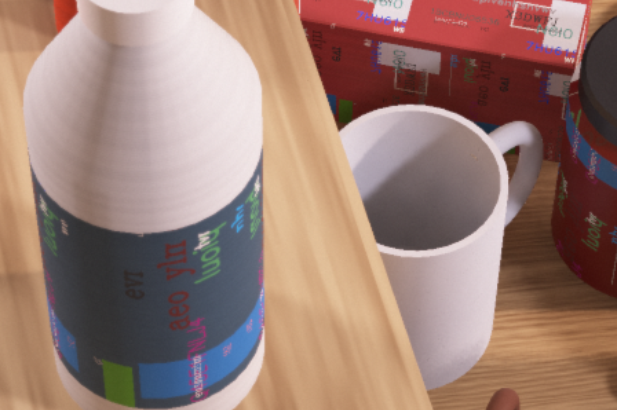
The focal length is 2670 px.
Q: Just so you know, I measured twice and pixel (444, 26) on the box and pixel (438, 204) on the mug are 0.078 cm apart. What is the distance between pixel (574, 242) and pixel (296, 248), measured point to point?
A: 0.312 metres.
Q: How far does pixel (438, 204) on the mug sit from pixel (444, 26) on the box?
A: That 0.078 cm doesn't fit this picture. I'd estimate 0.078 metres.
